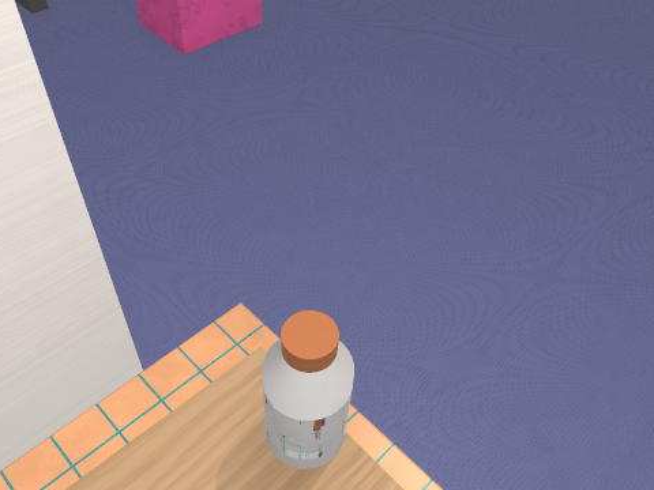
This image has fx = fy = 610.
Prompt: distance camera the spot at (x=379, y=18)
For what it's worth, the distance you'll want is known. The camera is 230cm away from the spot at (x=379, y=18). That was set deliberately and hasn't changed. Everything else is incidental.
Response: 230cm

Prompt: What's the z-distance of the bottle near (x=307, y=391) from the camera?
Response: approx. 29cm

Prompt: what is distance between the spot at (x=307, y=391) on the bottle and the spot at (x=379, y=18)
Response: approx. 222.5cm

